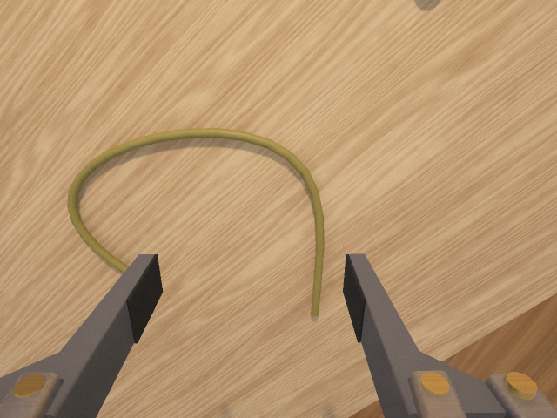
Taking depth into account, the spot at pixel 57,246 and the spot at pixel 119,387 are 12.2 cm apart.
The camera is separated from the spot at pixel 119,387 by 26.9 cm.
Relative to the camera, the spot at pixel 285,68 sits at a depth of 18.6 cm.
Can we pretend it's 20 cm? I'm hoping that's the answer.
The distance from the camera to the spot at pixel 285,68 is 18.6 cm.
